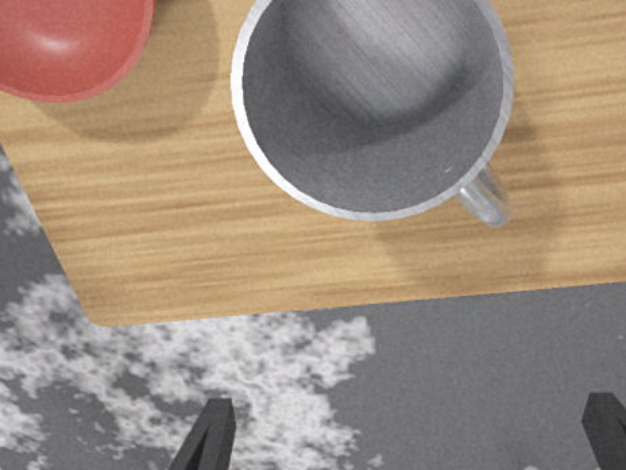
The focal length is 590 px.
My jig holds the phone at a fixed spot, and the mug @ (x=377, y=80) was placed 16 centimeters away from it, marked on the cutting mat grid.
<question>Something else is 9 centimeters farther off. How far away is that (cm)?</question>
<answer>25 centimeters</answer>
